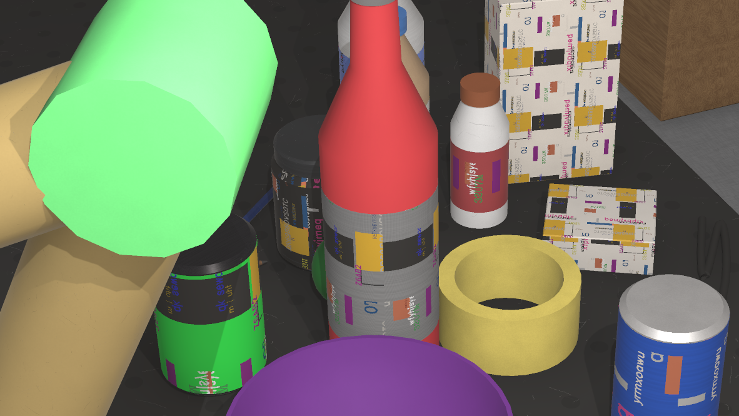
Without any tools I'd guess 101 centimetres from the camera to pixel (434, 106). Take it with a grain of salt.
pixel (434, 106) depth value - 142 centimetres.
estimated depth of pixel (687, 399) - 98 centimetres.
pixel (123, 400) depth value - 111 centimetres.
